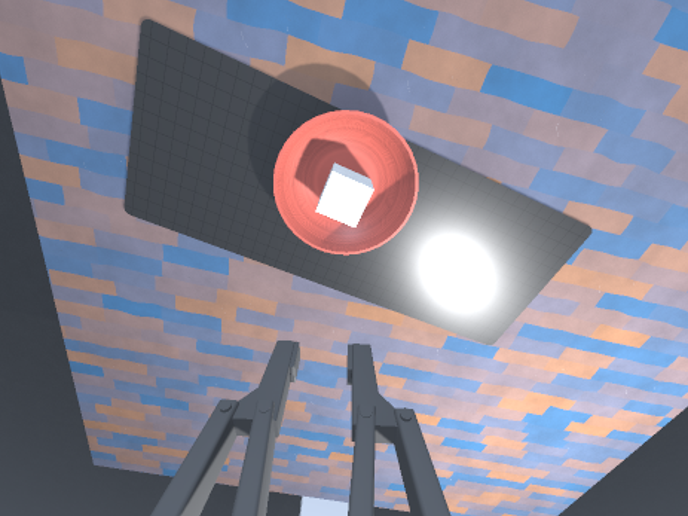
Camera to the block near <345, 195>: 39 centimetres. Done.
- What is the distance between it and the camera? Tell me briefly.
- 39 centimetres.
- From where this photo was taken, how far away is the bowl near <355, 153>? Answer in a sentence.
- The depth is 42.2 centimetres.
